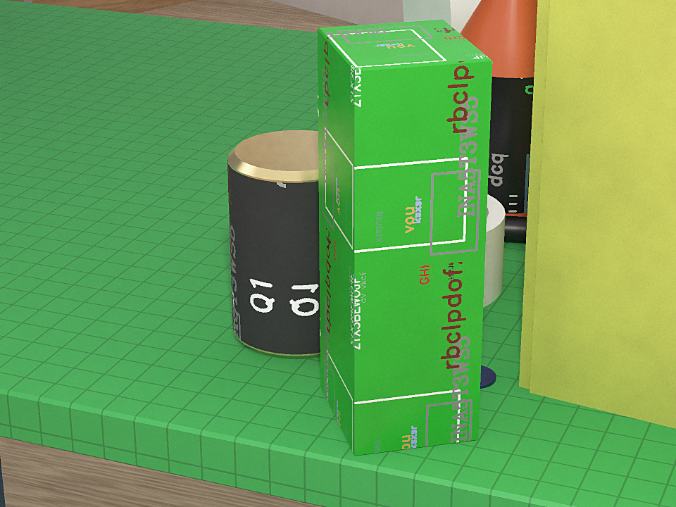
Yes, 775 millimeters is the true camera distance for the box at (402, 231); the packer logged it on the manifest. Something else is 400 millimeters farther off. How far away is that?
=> 1175 millimeters
